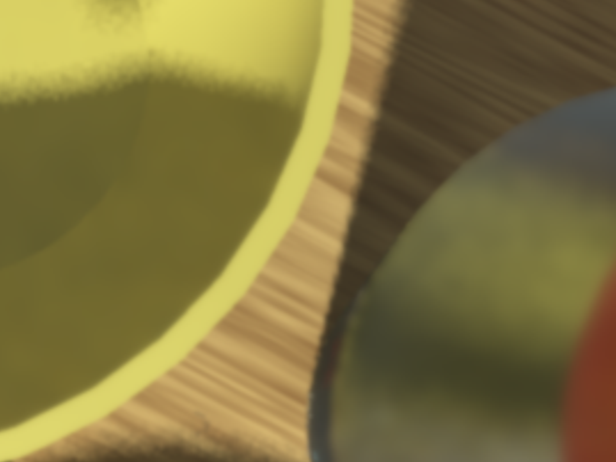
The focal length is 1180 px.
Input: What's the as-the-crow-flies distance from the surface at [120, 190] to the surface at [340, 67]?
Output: 0.042 m
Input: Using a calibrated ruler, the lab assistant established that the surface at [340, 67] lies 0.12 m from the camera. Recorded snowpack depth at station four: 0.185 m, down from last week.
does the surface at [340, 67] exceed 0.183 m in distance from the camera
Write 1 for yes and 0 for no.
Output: 0
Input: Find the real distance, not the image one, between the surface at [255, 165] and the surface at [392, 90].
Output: 0.03 m
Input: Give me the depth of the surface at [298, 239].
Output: 0.153 m
